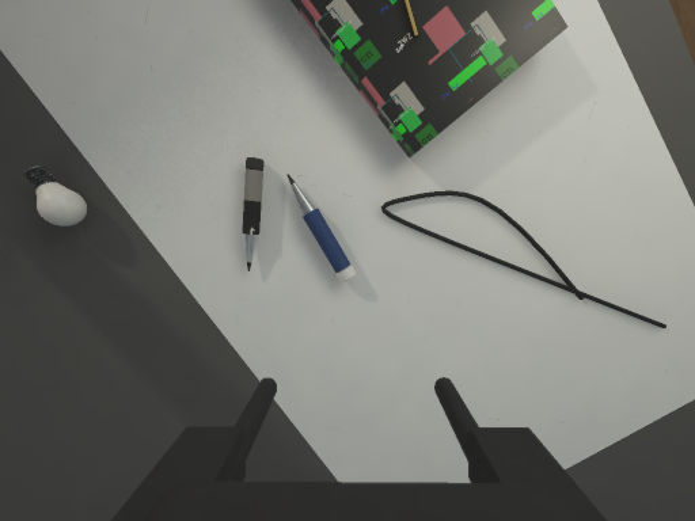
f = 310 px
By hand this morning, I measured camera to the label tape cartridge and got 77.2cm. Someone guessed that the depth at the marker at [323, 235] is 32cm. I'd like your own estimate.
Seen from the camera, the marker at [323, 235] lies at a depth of 23.4cm.
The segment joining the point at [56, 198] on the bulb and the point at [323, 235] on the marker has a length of 19cm.
